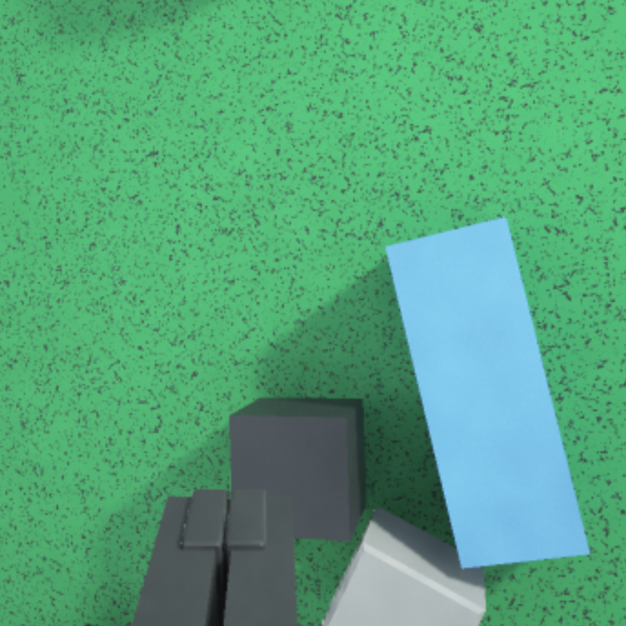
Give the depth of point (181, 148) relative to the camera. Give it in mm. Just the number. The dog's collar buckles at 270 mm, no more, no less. 241
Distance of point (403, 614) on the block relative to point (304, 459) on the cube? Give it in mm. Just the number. 48
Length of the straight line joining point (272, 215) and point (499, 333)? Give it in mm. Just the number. 86
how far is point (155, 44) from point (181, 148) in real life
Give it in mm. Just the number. 39
